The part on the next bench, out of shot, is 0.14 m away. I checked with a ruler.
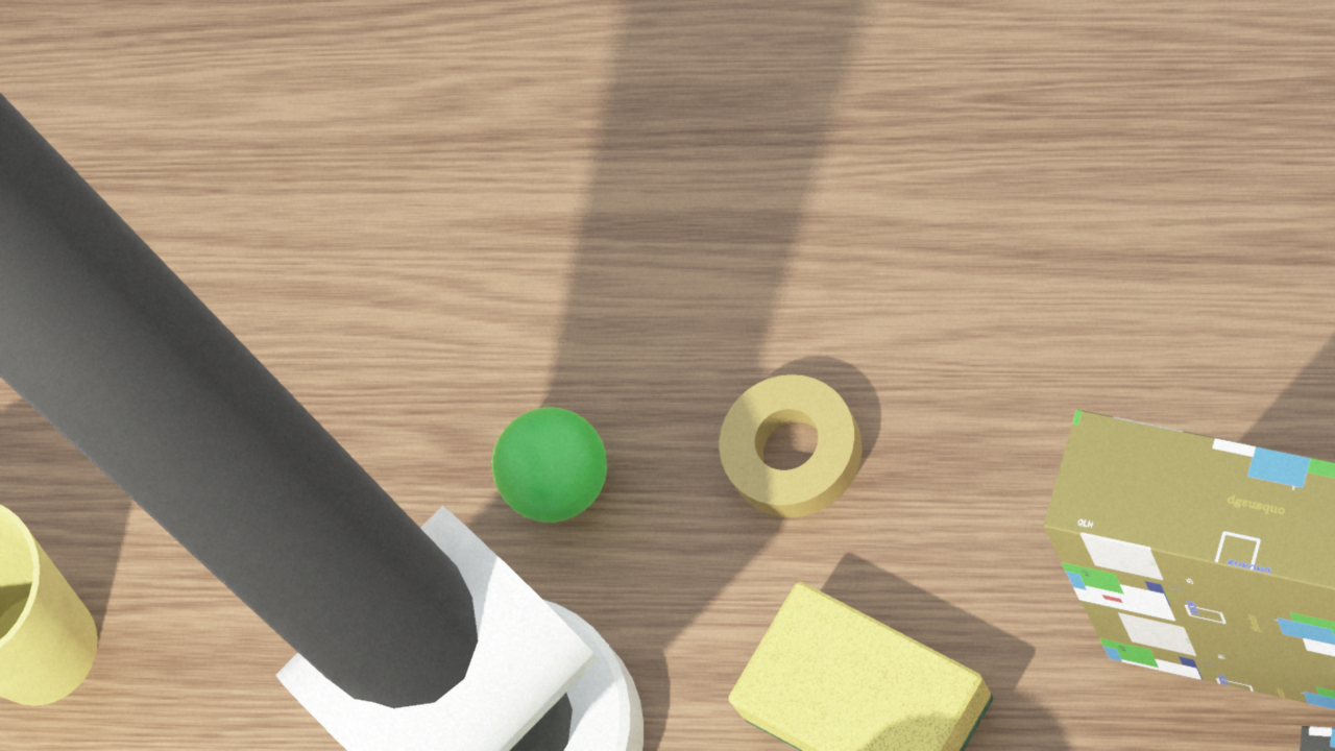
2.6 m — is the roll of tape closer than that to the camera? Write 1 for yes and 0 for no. 1
